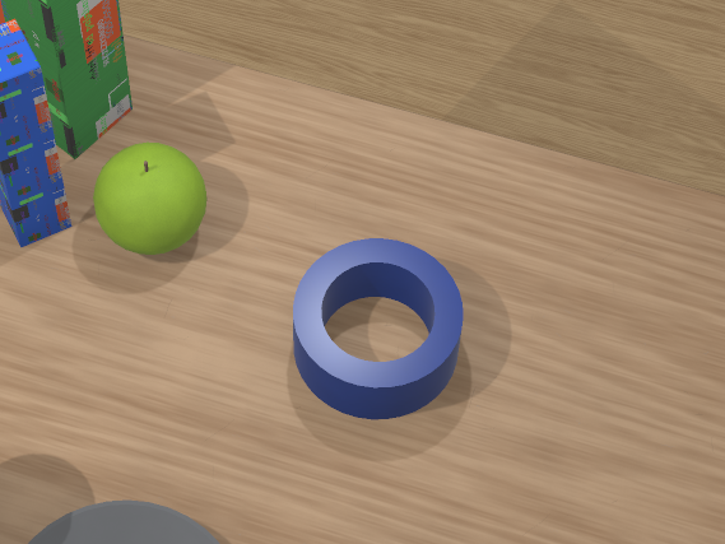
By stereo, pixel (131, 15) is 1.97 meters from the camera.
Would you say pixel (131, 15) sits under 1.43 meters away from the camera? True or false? false
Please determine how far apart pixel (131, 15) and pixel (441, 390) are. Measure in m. I get 1.05 meters.
